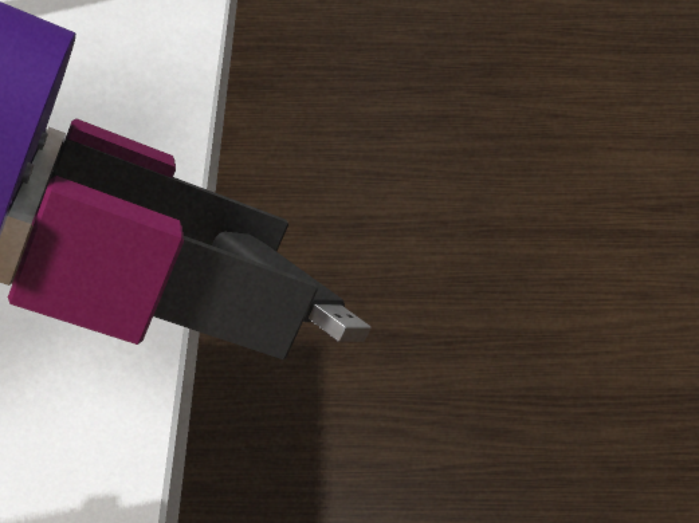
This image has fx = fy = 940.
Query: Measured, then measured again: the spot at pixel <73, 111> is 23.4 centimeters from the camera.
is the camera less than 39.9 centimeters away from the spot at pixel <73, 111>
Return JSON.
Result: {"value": true}
